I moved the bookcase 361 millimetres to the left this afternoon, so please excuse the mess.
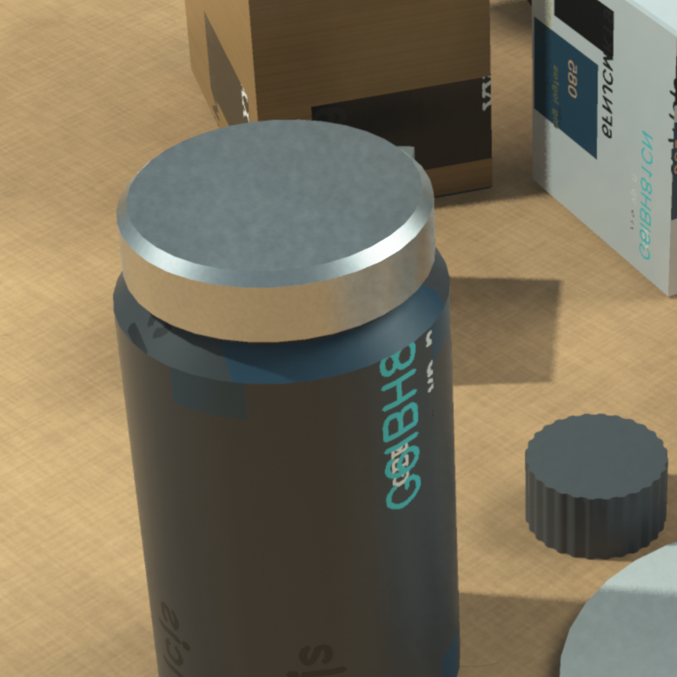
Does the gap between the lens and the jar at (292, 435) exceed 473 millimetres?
Nope

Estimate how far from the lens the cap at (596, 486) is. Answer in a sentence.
The distance between the lens and the cap at (596, 486) is 502 millimetres.

